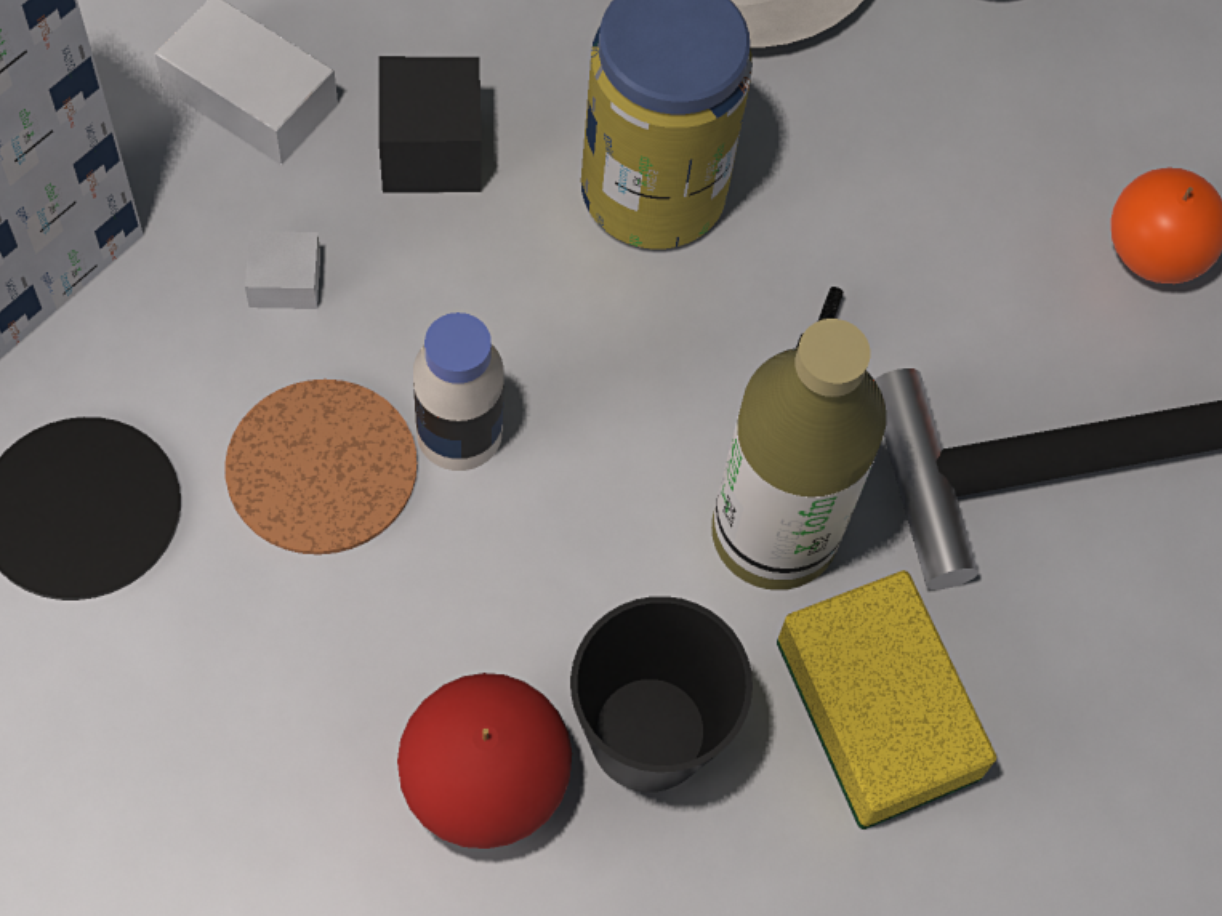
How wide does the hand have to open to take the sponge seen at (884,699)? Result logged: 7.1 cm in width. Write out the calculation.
True size: about 7.1 cm (as stated)
Answer: 7.1 cm
